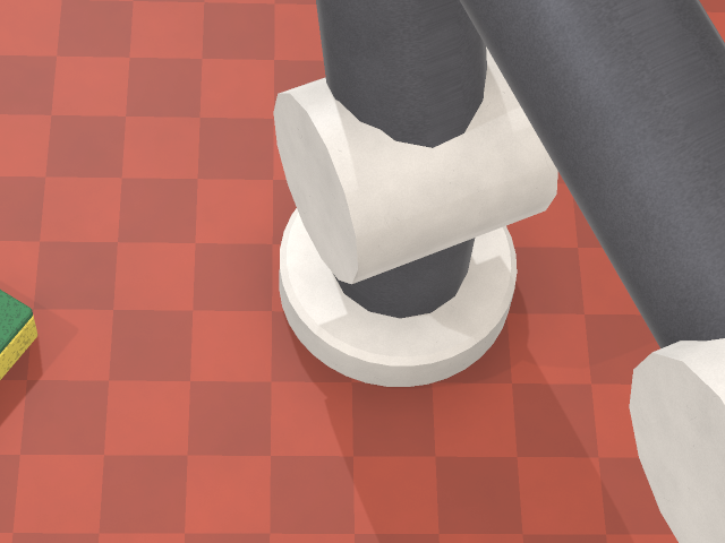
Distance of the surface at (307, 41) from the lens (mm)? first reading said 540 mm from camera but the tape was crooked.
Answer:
1124 mm
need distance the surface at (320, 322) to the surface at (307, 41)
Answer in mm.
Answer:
237 mm
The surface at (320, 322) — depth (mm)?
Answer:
976 mm
